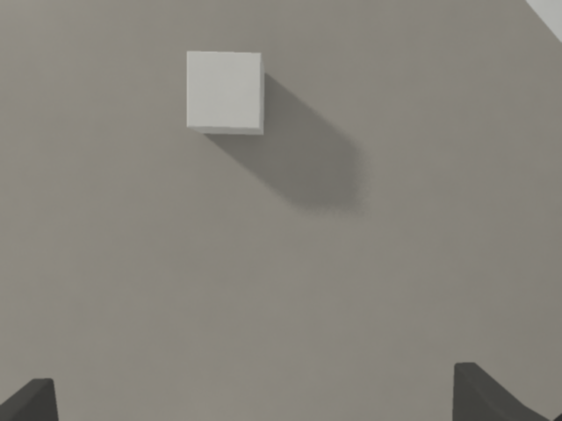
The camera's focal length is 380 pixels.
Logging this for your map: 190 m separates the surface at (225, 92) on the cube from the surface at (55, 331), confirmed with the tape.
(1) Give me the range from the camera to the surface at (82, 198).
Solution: 229 millimeters
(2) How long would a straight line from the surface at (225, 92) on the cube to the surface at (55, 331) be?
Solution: It looks closer to 186 millimeters, so I'd double-check that 190 m.
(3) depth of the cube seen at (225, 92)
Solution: 186 millimeters
